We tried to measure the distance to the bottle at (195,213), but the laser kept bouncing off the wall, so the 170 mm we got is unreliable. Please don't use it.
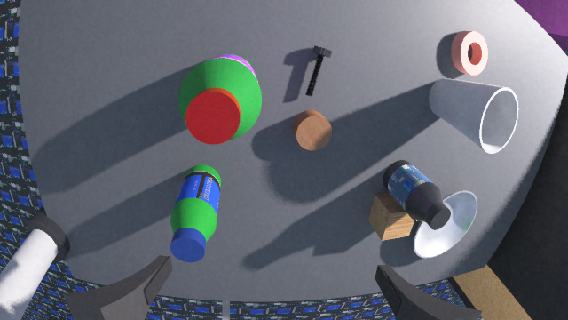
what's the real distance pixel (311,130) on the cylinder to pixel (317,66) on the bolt 67 mm
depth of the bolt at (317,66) 256 mm
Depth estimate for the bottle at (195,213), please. 219 mm
